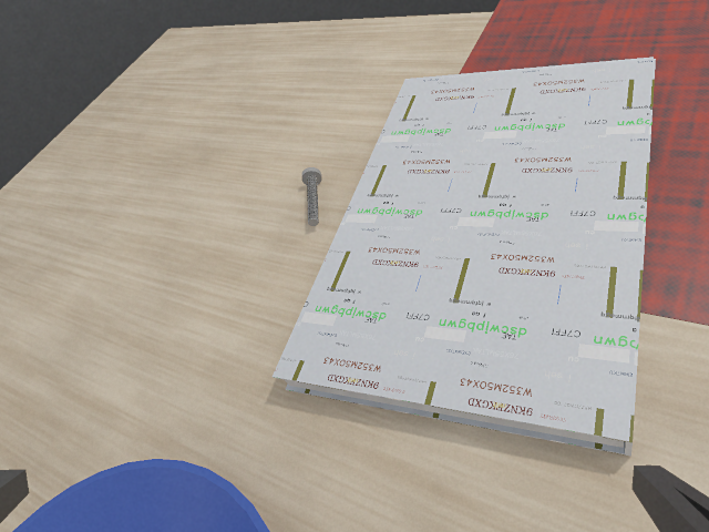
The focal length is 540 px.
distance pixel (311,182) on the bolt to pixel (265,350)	0.102 m
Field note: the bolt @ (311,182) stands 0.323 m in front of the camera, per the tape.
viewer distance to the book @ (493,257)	0.236 m
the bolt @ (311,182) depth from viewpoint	0.323 m
